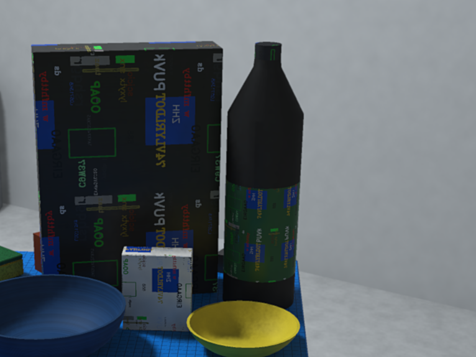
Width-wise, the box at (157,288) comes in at 7.8 cm.
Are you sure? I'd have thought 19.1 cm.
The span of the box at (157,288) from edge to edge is 7.8 cm.
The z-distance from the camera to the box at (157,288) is 112.2 cm.
